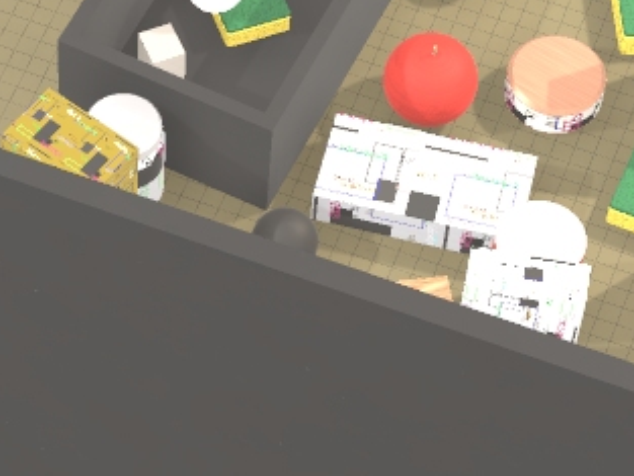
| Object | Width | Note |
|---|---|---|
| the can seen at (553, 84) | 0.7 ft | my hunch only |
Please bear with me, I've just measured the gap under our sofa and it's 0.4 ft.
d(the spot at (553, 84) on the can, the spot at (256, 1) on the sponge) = 0.9 ft
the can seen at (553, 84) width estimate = 0.3 ft
